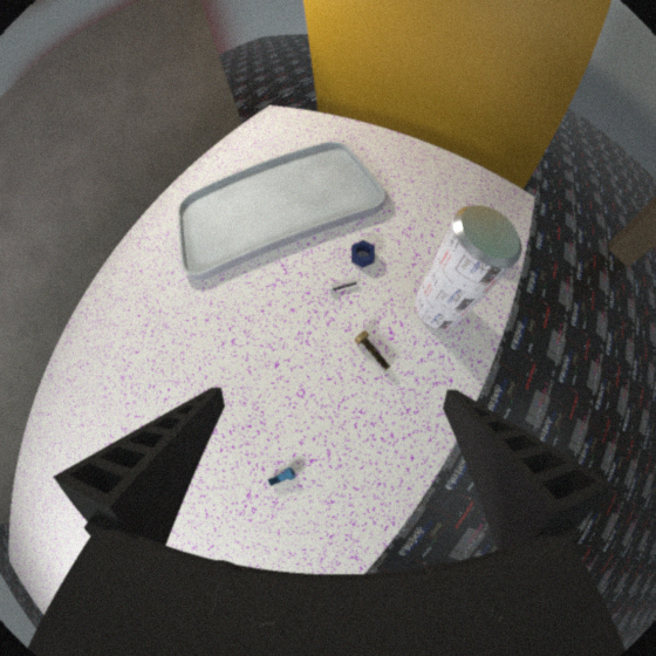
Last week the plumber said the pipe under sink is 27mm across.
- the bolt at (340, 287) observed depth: 286mm
